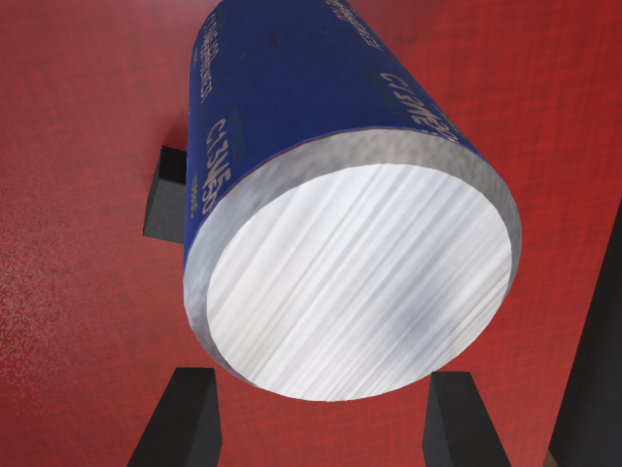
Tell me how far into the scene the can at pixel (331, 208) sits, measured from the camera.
Approximately 89 millimeters.
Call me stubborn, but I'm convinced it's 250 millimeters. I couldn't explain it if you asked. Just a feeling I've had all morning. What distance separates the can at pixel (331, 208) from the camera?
Around 89 millimeters.
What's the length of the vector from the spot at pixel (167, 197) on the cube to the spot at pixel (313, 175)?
roughly 119 millimeters
